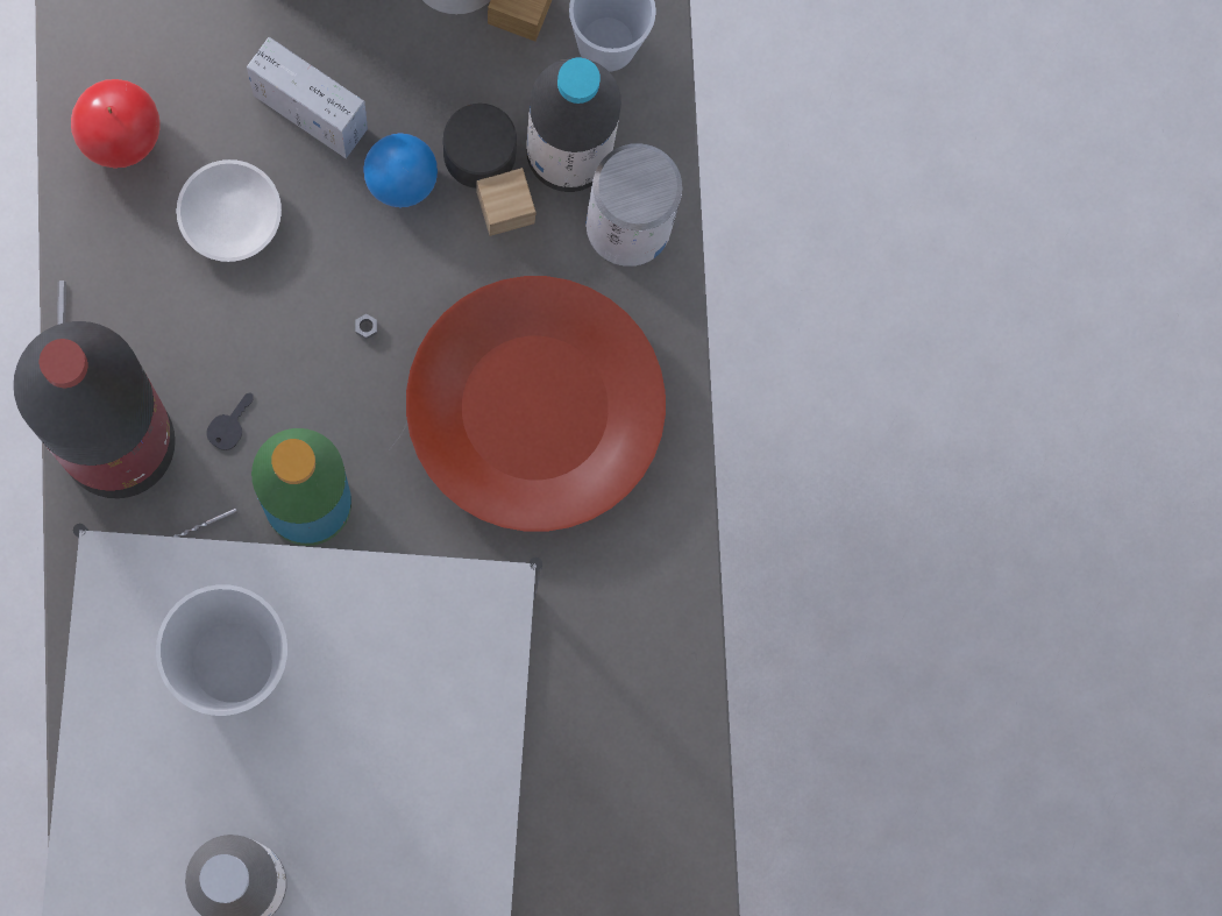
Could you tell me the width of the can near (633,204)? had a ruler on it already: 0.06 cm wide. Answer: About 0.06 m, going by the photo. Is 0.06 cm a typo?
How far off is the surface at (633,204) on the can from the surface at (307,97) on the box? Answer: 0.26 m
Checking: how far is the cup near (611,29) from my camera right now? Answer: 2.25 m
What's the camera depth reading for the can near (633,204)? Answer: 2.11 m
